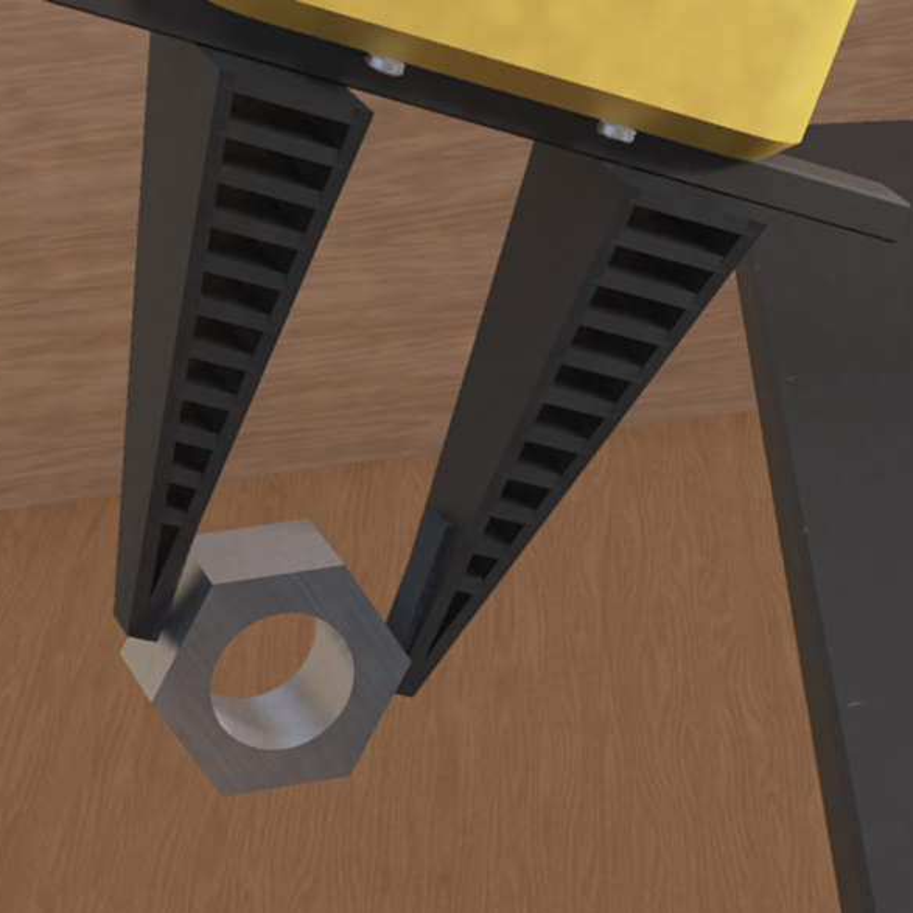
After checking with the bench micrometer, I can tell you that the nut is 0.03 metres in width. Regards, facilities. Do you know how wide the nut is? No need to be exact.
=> Width-wise, the nut comes in at 0.03 metres.
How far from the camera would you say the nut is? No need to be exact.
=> The depth at the nut is 0.51 metres.
